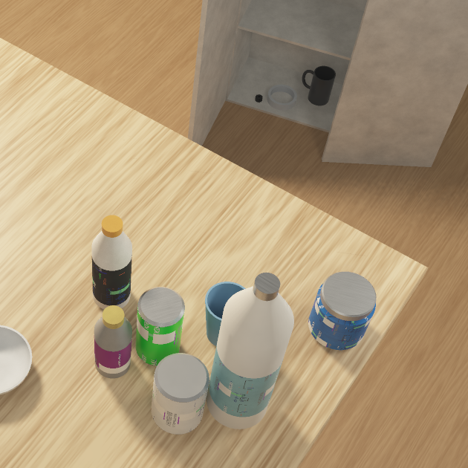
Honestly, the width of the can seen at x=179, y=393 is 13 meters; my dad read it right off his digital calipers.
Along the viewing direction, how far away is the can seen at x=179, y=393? 1.22 meters.
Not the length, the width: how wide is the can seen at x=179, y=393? About 0.07 meters, going by the photo. Is 13 meters a typo?
